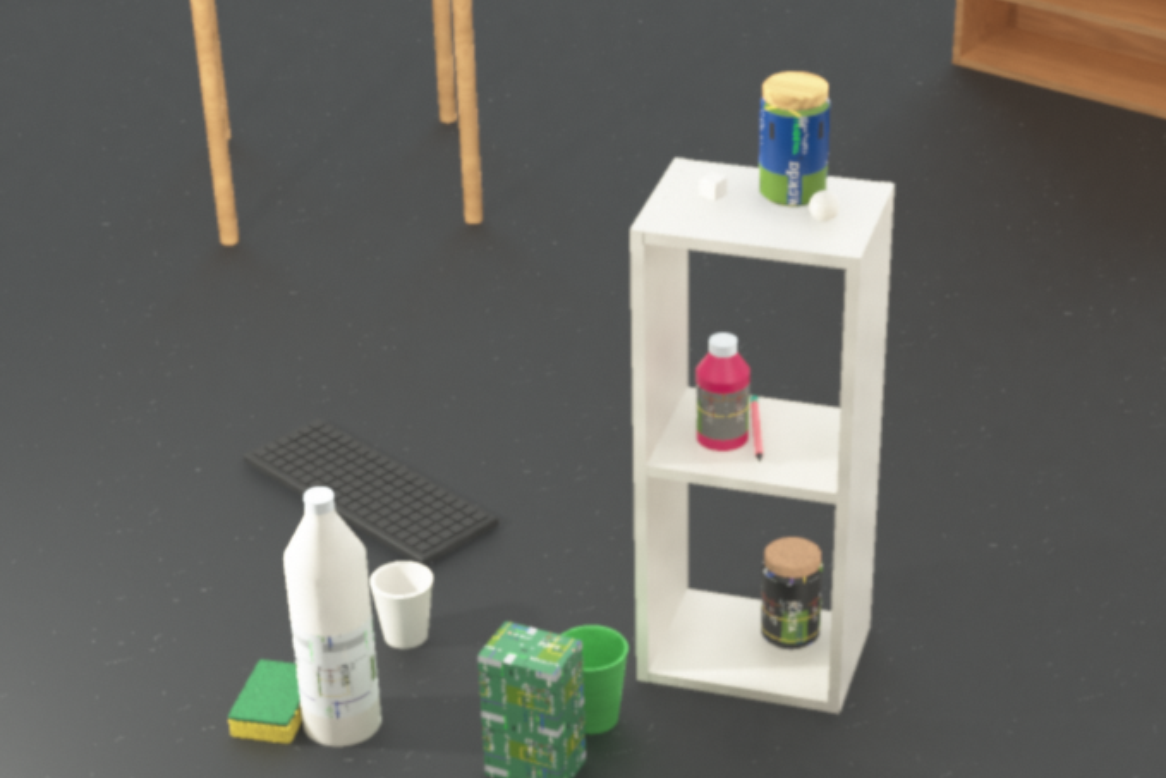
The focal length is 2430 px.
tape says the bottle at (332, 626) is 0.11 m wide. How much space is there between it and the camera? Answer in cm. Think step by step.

True size ≈ 11.0 cm, as given
Endpoints: (292, 620), (369, 612)
Size in pixels = √((369 − 292)² + (620 − 612)²) = 77 px
Depth = focal length × true size / size in pixels = 2430 × 11.0 / 77 = 347.1 cm
